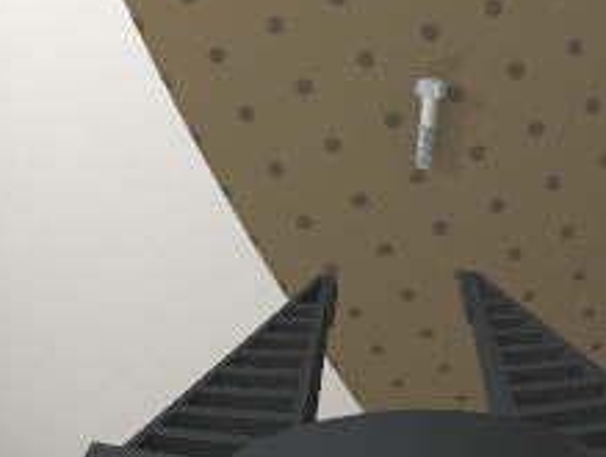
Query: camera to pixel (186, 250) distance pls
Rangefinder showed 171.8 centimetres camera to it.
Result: 171.8 centimetres.
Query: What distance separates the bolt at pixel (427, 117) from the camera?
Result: 44.9 centimetres.
